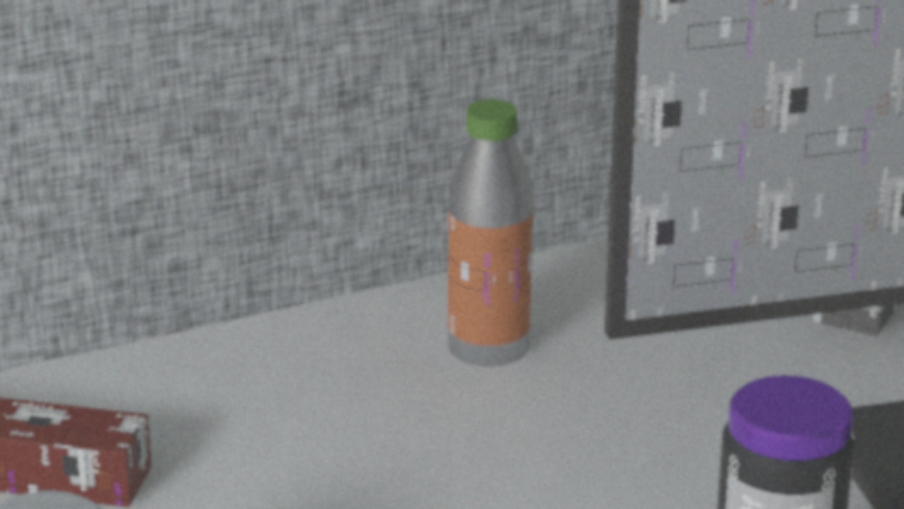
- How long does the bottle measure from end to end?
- 0.17 m
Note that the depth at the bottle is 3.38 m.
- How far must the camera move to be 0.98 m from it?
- 2.4 m
